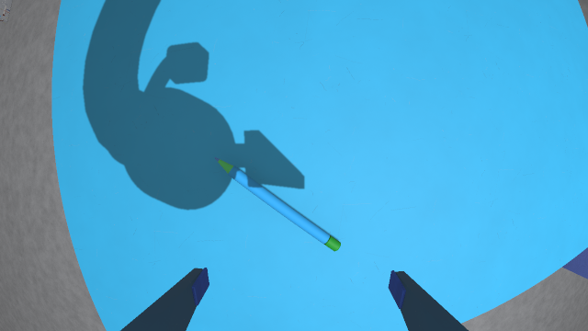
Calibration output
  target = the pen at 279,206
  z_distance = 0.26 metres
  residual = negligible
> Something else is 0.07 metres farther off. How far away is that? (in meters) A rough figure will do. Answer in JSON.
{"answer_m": 0.33}
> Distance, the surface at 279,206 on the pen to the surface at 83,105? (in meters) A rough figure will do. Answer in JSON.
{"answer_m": 0.29}
